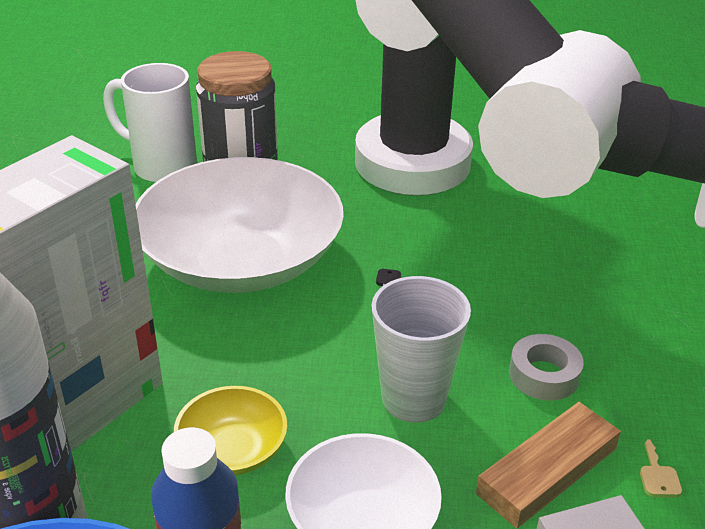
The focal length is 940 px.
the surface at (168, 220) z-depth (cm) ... 87
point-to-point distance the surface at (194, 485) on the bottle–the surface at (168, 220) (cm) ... 39
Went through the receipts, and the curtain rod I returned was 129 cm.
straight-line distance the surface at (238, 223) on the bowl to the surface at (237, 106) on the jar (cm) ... 11
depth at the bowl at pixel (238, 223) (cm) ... 90
